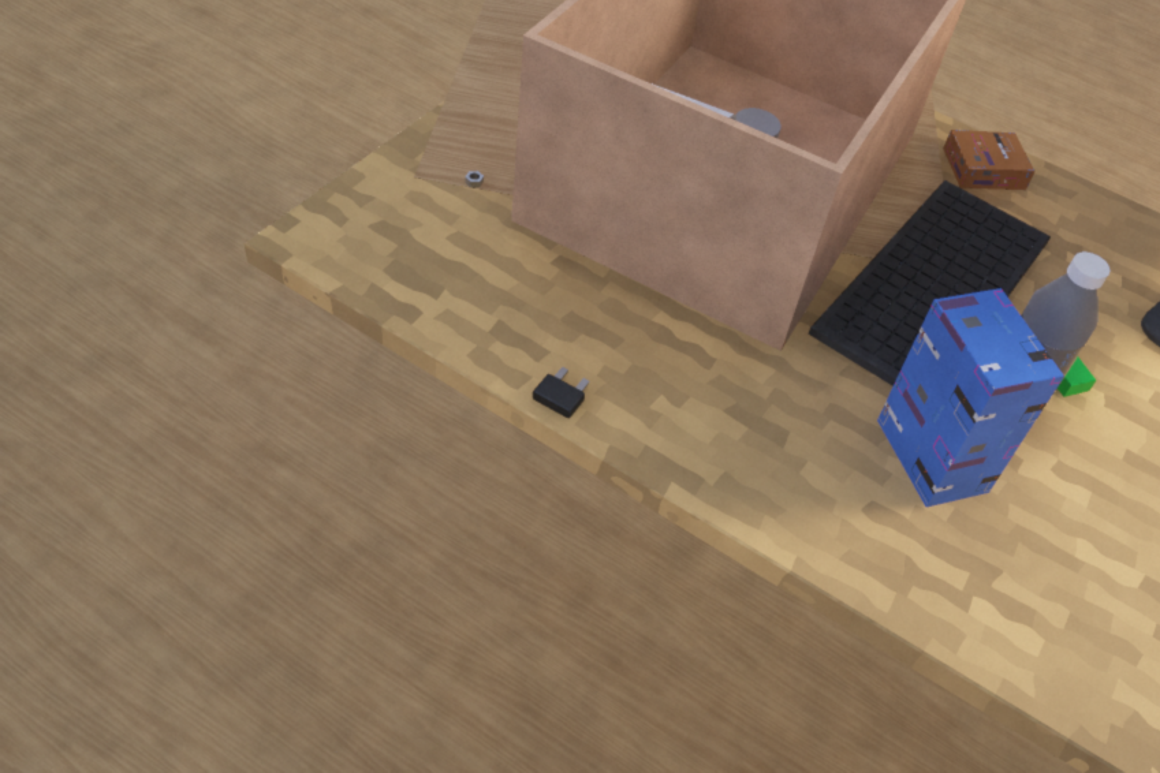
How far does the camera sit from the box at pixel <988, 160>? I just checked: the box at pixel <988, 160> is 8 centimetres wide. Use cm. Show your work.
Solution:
Actual size = 8.0 cm (as stated)
Edges: (947, 158), (1029, 161)
Apparent size = √((1029 - 947)² + (161 - 158)²) = 82 px
Focal length ≈ 1100 px
Depth = focal length × actual size / apparent size = 1100 × 8.0 / 82 = 107.3 cm
